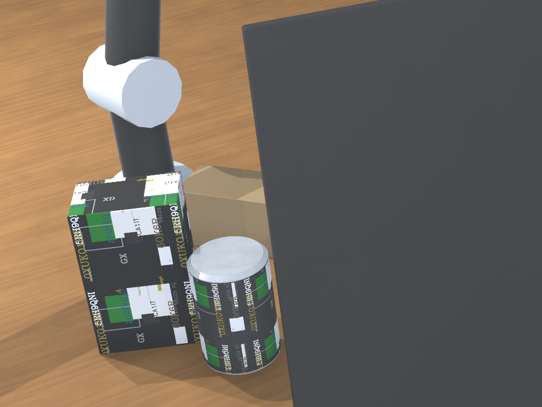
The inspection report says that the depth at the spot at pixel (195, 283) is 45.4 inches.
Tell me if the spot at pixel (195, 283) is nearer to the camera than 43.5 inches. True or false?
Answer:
False.
